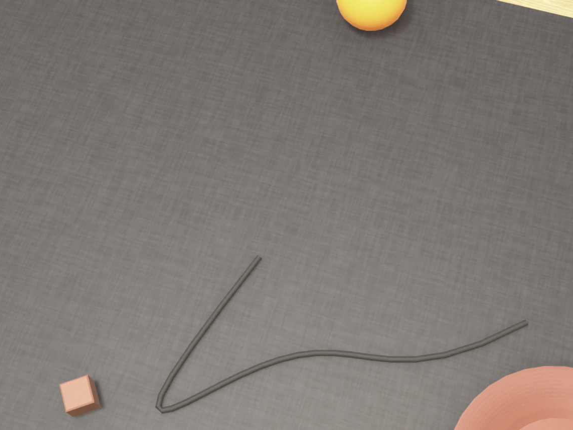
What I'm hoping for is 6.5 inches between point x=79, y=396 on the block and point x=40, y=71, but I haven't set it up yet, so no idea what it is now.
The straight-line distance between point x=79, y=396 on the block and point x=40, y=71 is 15.4 inches.
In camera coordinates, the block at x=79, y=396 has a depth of 31 inches.
